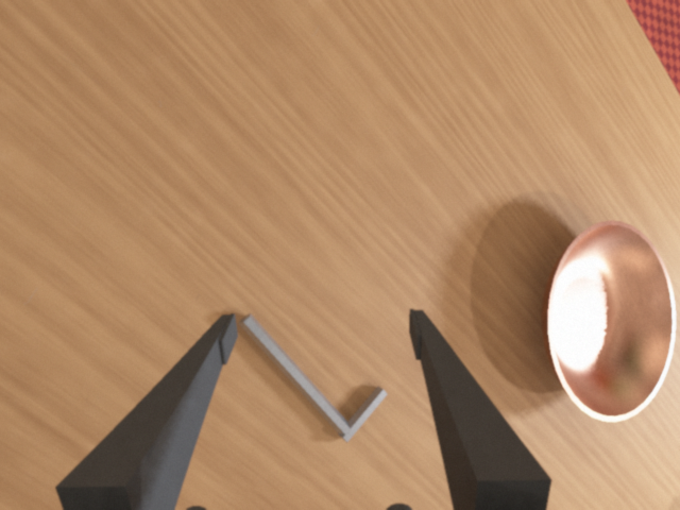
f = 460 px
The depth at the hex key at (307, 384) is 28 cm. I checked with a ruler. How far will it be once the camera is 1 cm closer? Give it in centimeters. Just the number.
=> 27
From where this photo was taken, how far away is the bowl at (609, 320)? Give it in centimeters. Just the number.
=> 41.5
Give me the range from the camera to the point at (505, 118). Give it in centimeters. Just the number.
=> 37.4
